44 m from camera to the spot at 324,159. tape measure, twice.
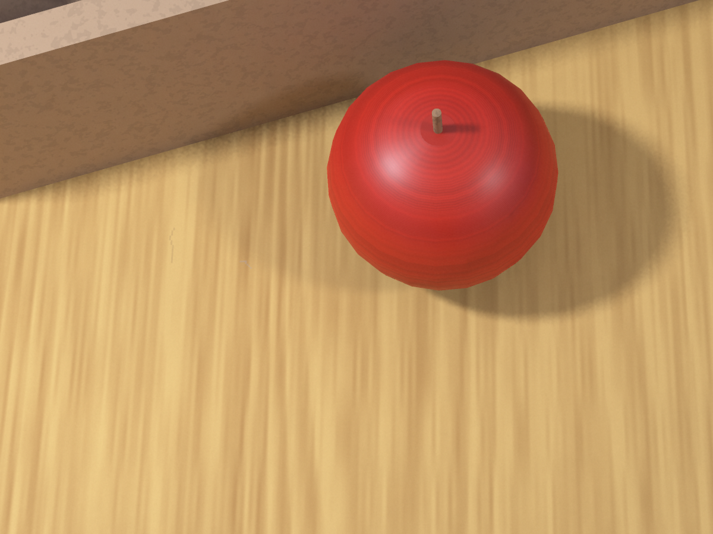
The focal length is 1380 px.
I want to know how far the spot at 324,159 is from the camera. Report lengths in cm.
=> Roughly 43.9 cm. The 44 m figure must have the wrong number or unit.
